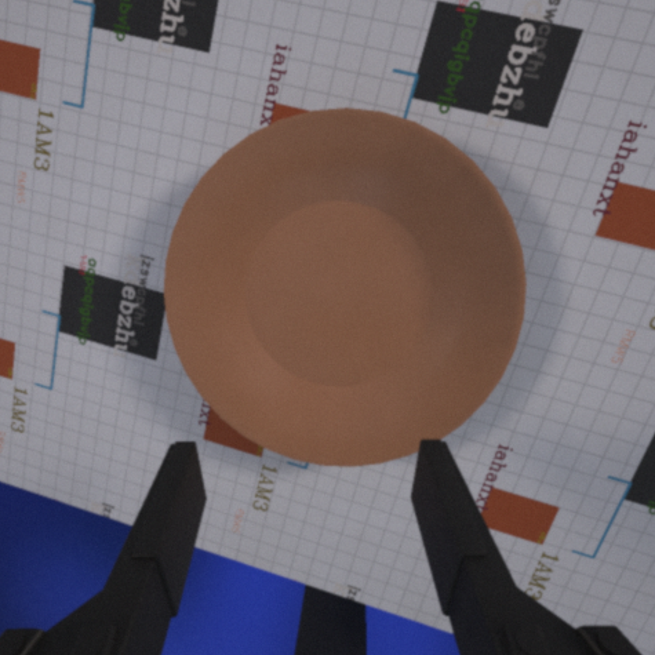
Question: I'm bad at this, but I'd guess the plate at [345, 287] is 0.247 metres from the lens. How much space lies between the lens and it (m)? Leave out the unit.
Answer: 0.222

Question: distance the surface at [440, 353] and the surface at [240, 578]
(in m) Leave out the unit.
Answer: 1.468

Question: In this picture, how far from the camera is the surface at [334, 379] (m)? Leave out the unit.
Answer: 0.235

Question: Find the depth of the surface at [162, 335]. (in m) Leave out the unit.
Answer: 0.242

